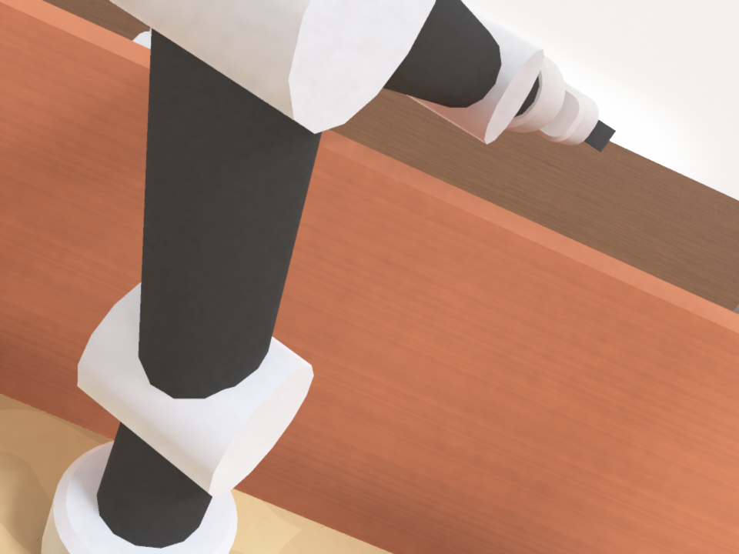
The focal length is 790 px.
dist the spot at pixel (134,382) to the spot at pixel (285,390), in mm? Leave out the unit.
51
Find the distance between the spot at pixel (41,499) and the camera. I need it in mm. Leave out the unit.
344
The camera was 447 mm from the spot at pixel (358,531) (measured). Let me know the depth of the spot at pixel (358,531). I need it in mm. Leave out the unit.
447
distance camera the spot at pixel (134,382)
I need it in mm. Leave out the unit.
264
